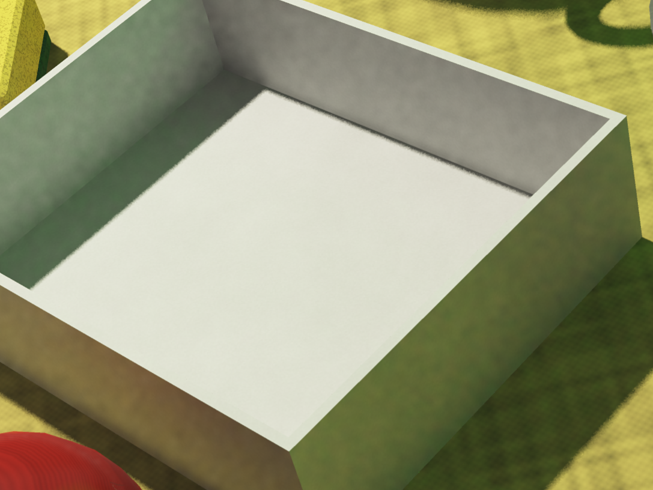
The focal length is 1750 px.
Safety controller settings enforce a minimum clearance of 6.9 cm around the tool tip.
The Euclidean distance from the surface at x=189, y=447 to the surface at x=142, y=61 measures 15.9 cm.
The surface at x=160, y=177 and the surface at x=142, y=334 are 6.9 cm apart.
